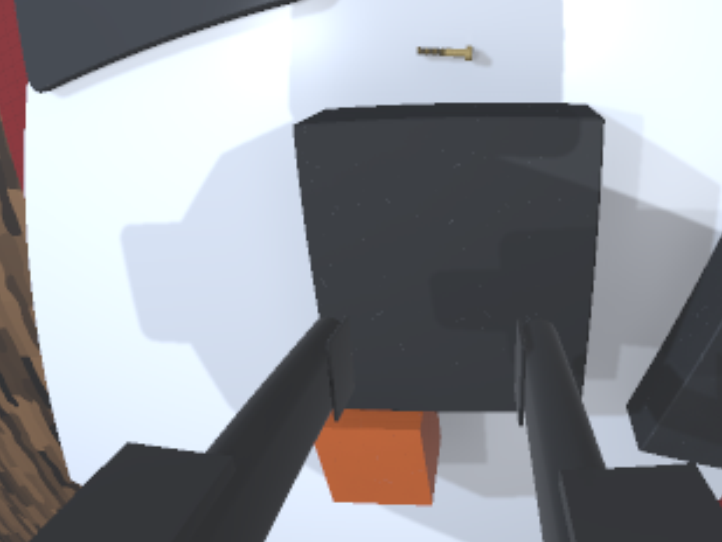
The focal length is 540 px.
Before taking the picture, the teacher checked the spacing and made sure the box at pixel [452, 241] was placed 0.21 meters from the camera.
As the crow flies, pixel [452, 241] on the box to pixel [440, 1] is 0.106 meters.
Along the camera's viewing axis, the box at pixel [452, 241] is 0.21 meters out.
